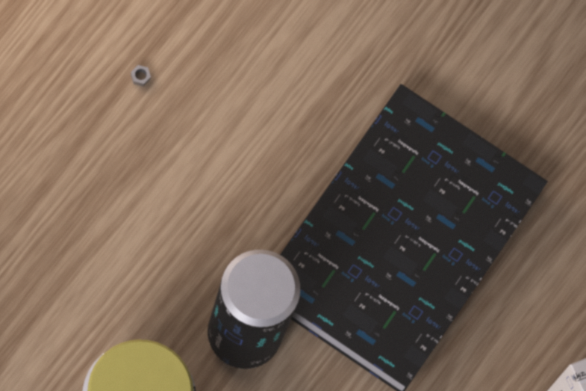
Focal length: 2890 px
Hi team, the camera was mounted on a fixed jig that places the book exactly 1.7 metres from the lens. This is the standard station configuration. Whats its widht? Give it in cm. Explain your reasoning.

Depth ≈ 170.0 cm (your figure)
Endpoints: (327, 187), (474, 288)
Size in pixels = √((474 - 327)² + (288 - 187)²) = 178 px
Real size = depth × size in pixels / focal length = 170.0 × 178 / 2890 = 10.5 cm
